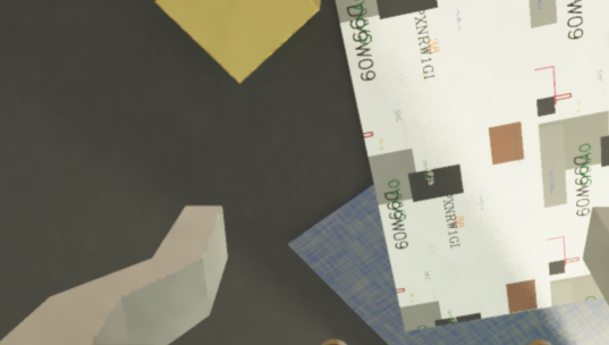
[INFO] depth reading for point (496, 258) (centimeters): 35
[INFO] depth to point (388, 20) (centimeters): 29
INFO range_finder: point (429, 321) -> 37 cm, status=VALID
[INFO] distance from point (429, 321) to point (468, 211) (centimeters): 8
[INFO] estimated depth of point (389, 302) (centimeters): 36
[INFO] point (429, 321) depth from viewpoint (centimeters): 37
